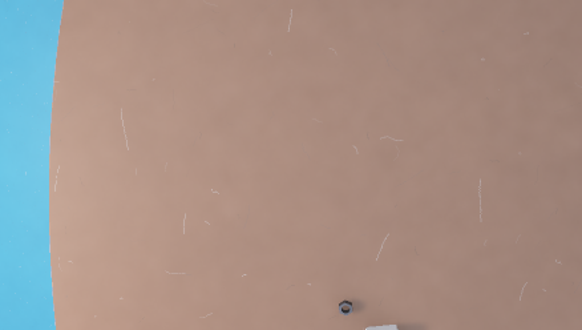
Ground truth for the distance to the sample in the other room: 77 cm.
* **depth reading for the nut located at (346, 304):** 45 cm.
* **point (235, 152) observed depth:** 44 cm.
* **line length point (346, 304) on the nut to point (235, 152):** 18 cm.
